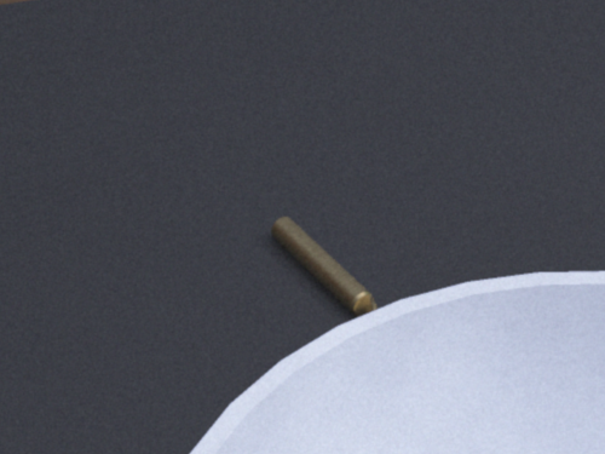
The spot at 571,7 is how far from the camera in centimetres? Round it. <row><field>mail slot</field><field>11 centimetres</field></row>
37 centimetres
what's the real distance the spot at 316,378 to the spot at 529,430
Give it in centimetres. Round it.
4 centimetres
